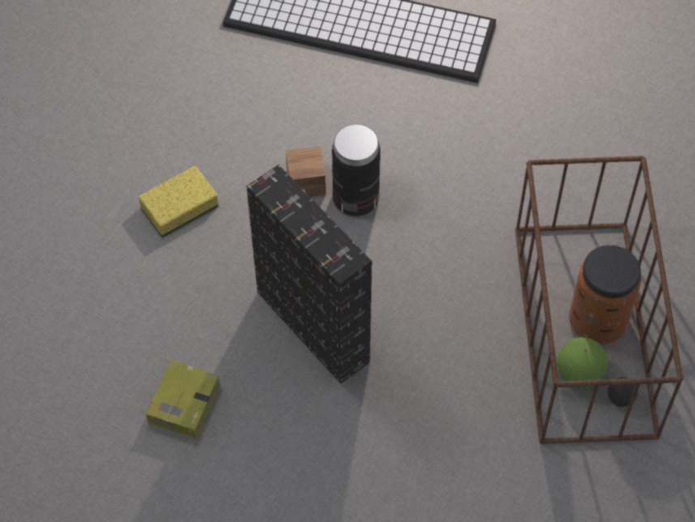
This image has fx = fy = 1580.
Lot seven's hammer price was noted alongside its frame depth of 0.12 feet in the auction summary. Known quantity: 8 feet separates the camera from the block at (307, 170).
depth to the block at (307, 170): 8 feet
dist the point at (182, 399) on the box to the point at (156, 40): 2 feet
